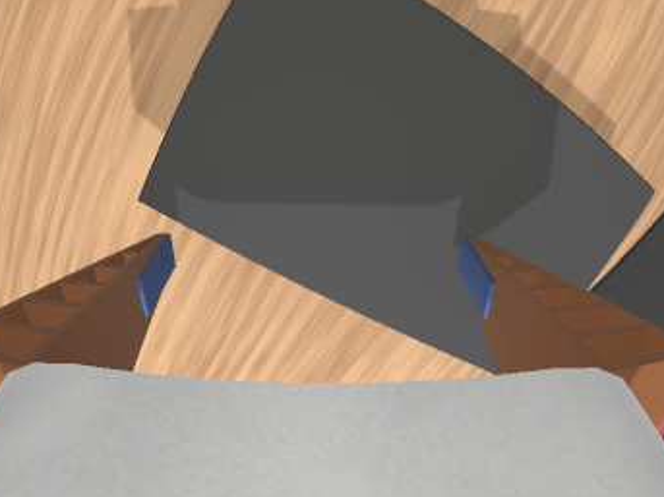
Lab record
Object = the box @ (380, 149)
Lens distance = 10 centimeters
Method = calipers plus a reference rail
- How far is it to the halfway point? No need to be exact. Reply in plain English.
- Going by the figure you gave, it's 5 centimeters.
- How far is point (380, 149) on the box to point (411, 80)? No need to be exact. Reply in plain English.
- Straight line: 2 centimeters.
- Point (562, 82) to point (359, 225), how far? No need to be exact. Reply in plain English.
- It comes to 8 centimeters.
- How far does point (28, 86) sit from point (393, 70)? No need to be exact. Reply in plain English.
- Straight line: 12 centimeters.
